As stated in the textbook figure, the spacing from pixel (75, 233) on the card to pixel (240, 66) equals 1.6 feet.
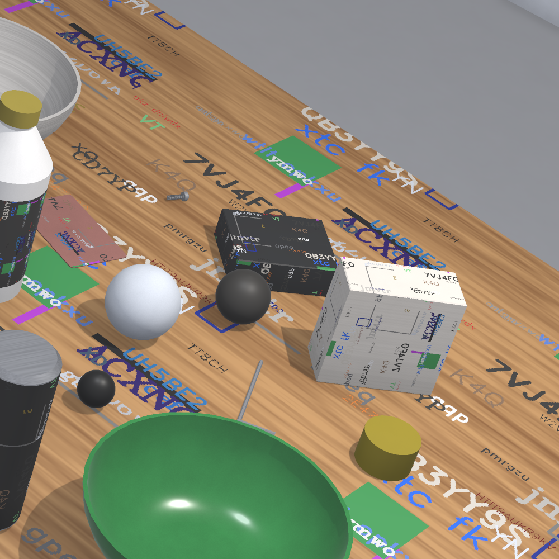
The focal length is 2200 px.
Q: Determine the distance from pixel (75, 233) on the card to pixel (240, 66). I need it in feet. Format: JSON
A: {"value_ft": 1.6}
